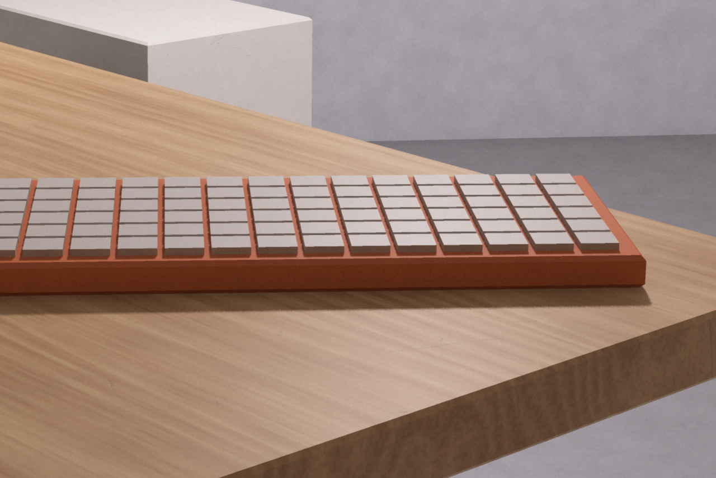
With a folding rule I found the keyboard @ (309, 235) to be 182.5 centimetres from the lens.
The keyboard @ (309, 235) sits 182.5 centimetres from the camera.
